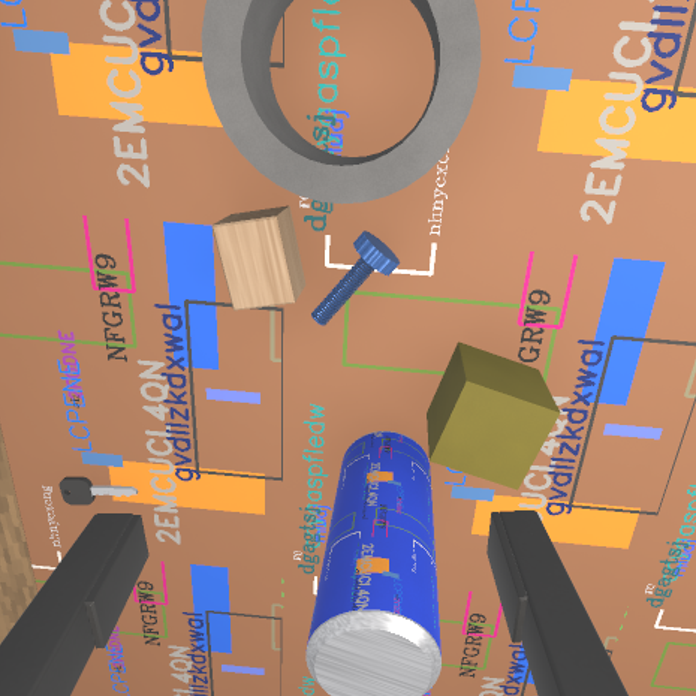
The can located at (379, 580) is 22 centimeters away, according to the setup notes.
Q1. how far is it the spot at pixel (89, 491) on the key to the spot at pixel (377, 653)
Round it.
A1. It comes to 24 centimeters.

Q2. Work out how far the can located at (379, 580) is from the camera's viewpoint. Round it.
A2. The stated value is 22 centimeters.

